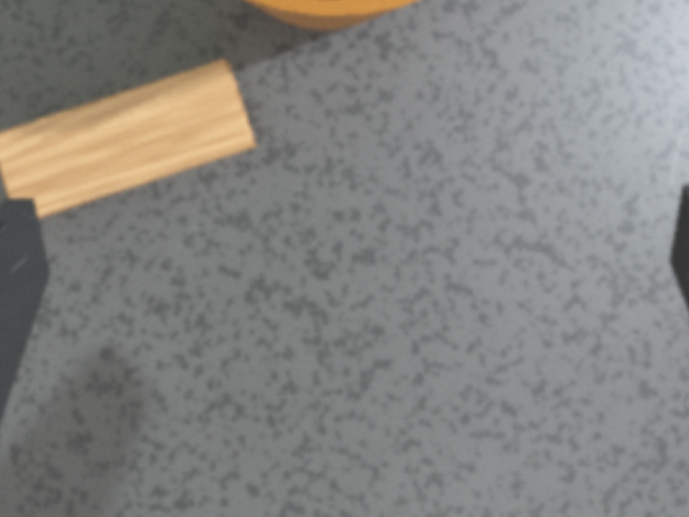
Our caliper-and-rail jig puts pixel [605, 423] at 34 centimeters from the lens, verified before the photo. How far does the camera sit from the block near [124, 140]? 31.4 centimeters from the camera.
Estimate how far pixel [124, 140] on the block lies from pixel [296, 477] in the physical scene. 11.5 centimeters
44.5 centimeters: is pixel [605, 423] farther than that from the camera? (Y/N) N
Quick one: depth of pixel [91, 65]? The depth is 32.8 centimeters.
